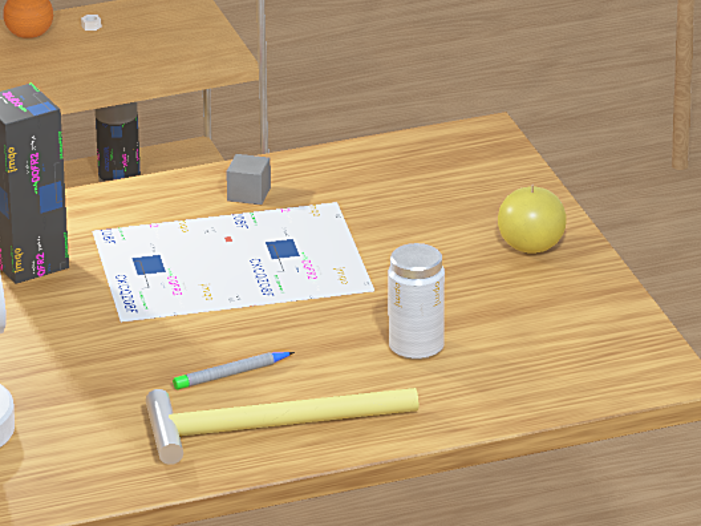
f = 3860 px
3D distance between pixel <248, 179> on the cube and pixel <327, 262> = 0.17 metres
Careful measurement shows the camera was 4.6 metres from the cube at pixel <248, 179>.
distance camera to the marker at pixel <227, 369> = 4.28 metres
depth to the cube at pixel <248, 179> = 4.6 metres
